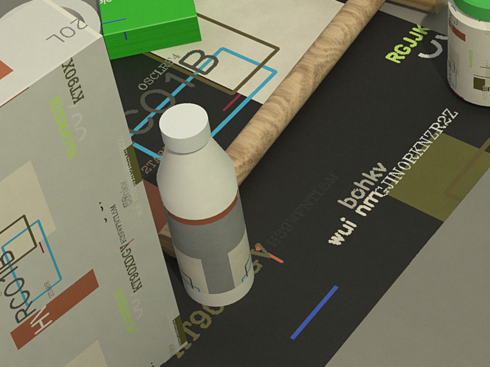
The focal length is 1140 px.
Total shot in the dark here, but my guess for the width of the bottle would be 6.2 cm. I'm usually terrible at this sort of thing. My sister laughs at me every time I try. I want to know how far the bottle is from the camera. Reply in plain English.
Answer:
About 71.8 cm.
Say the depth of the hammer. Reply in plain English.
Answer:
91.4 cm, roughly.
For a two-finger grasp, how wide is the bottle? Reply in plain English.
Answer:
It measures about 4.9 cm.
